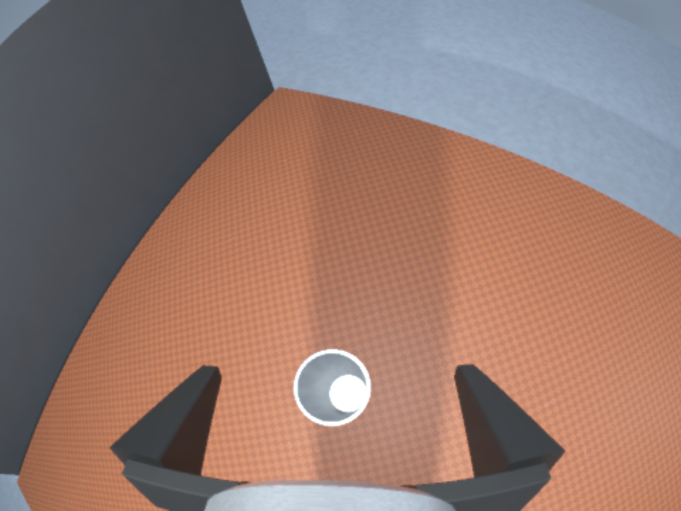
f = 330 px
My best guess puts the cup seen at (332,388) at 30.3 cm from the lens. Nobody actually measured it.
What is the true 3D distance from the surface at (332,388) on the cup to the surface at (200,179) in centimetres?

46.2 cm.

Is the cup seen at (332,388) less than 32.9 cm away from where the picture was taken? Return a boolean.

False

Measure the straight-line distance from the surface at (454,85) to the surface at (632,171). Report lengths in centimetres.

116.3 cm.

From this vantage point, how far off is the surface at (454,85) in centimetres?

175.7 cm.

